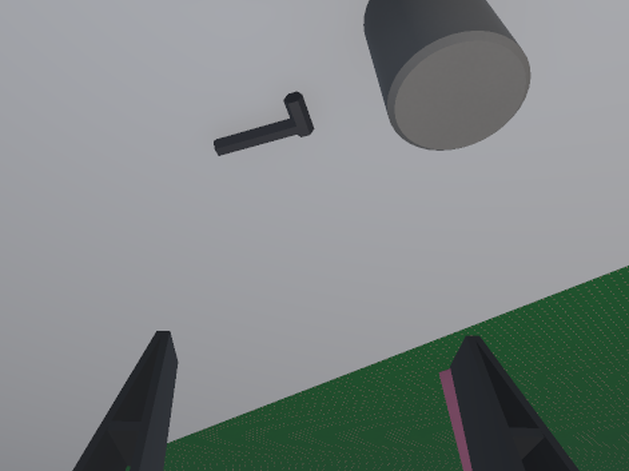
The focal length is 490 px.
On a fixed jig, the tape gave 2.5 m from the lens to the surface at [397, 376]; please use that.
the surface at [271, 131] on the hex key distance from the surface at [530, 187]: 0.11 m
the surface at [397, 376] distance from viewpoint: 2.5 m
